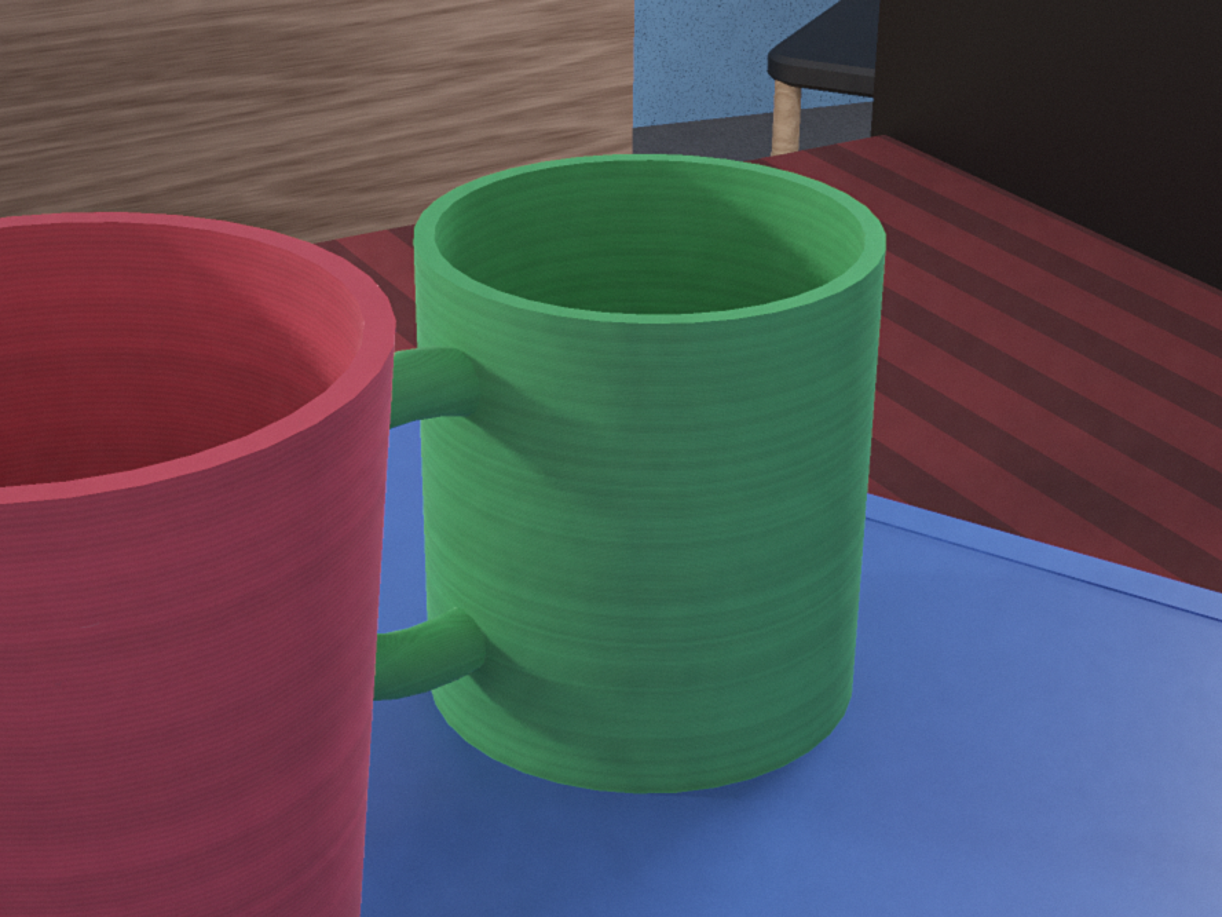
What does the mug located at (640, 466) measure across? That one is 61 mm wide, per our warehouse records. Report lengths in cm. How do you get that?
Actual size ≈ 6.1 cm (from the question)
So the width is 6.1 cm.
